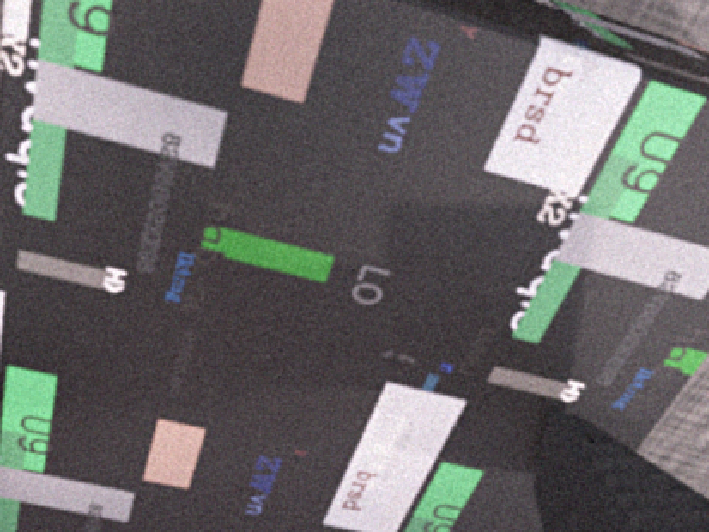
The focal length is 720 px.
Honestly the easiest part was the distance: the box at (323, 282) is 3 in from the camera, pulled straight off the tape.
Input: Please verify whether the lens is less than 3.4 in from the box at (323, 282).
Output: Yes.
